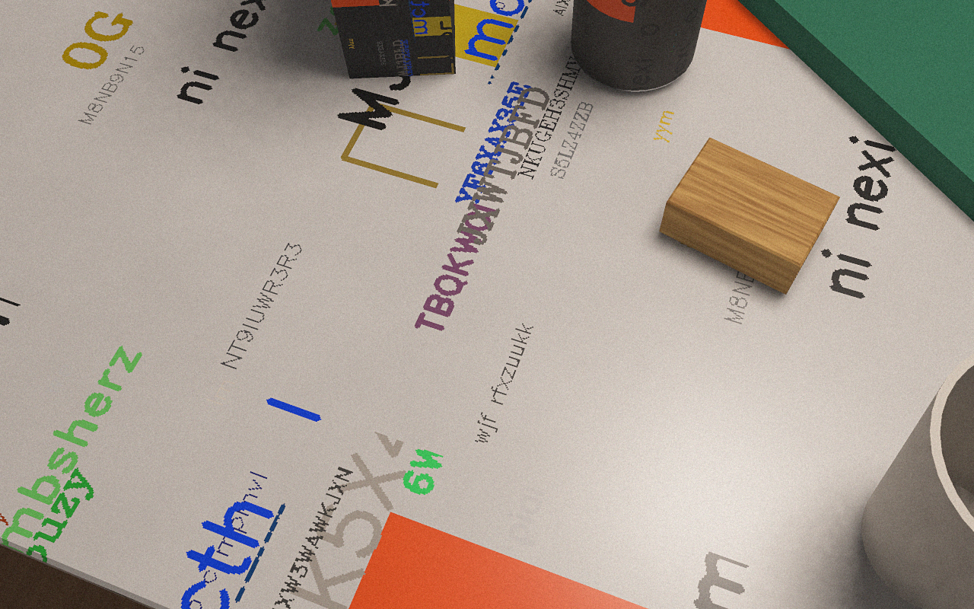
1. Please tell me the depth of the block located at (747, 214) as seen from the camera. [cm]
Roughly 40.9 cm from the viewpoint.
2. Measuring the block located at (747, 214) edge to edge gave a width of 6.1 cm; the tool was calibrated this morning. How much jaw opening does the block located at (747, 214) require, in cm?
6.1 cm
